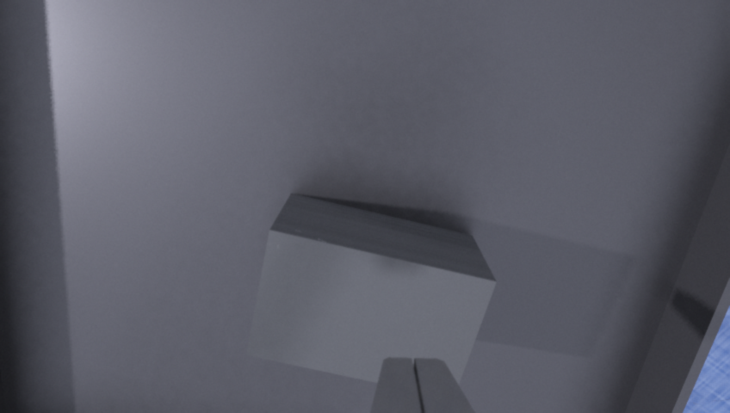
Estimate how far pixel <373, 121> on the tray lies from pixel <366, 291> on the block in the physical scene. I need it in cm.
The 3D distance between pixel <366, 291> on the block and pixel <373, 121> on the tray comes to 5.6cm.

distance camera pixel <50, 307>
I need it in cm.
The camera depth at pixel <50, 307> is 18.1cm.

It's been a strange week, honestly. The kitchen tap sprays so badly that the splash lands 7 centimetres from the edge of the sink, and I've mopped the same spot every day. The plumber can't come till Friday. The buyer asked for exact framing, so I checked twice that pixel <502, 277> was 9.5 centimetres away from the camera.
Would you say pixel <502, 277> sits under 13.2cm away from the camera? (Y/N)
Y

